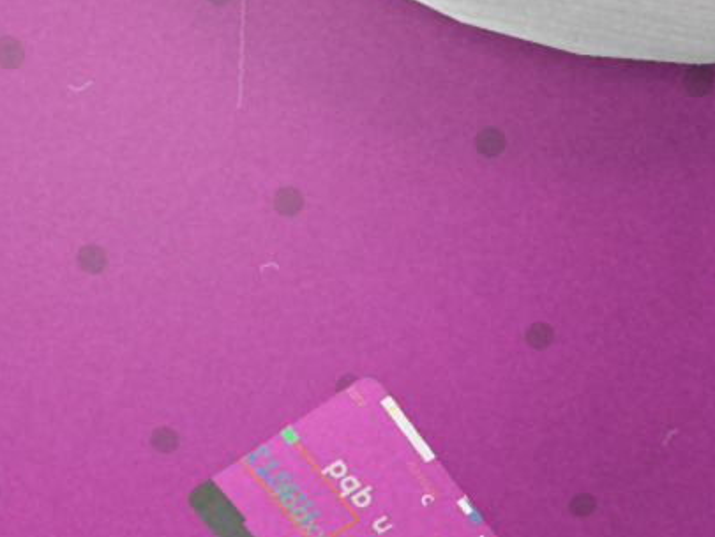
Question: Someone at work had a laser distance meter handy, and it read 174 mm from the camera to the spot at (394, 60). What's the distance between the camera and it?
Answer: 174 mm

